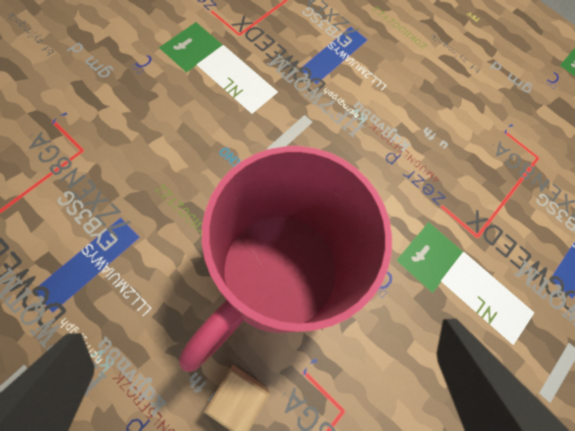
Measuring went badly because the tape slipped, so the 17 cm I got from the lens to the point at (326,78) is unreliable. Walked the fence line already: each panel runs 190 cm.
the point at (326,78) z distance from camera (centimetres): 31.2
